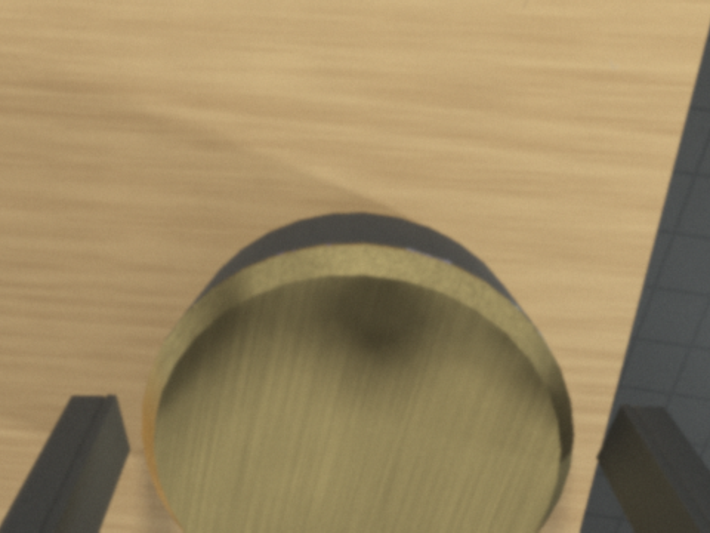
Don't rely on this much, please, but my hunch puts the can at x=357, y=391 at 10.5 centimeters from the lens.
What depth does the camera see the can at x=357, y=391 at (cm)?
9.5 centimeters.
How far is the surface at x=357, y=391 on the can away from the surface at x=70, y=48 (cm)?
9.4 centimeters.
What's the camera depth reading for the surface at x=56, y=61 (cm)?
11 centimeters.
